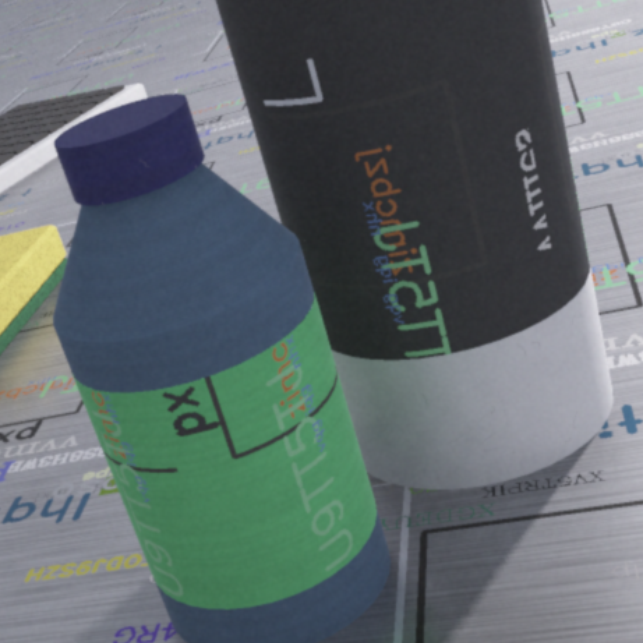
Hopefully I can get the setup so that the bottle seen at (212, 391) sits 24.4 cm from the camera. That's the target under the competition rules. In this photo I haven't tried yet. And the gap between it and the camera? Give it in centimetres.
~24.5 cm

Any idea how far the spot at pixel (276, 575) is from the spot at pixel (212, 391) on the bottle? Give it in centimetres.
~4.9 cm

